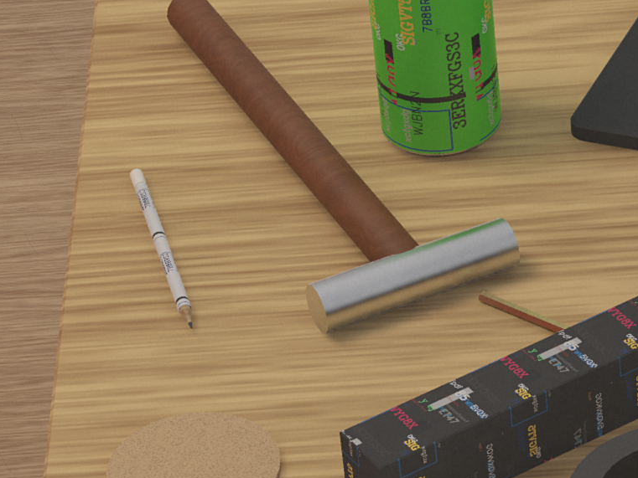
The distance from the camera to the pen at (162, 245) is 2.2 m.
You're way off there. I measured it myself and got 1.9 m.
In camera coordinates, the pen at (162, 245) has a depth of 1.9 m.
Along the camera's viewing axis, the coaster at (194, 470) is 1.8 m out.
